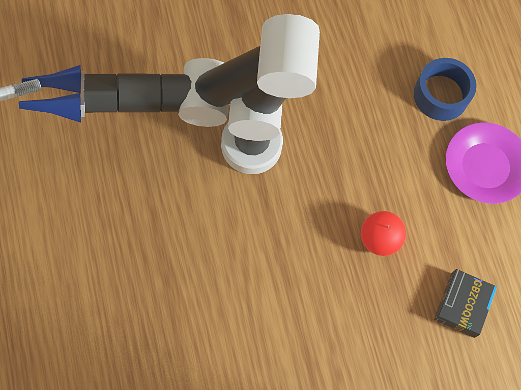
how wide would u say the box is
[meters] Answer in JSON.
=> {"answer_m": 0.07}
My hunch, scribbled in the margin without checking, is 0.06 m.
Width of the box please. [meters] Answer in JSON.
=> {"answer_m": 0.07}
